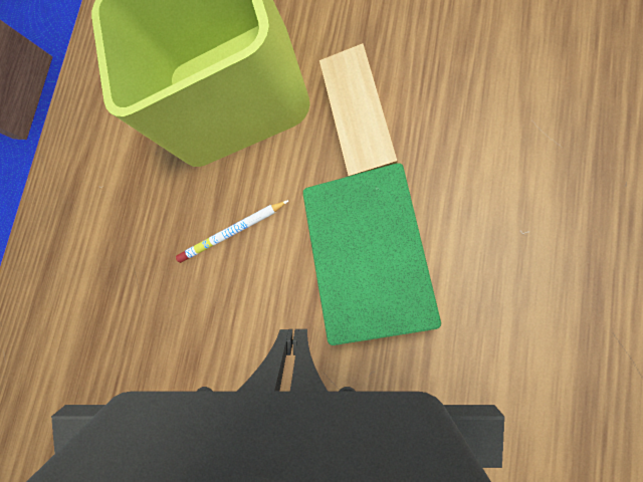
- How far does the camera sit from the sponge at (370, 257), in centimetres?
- about 24.8 cm
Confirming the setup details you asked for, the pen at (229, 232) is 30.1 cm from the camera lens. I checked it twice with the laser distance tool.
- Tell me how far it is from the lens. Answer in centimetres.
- 30.1 cm
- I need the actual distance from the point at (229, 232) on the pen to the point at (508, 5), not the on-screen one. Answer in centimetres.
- about 27.5 cm
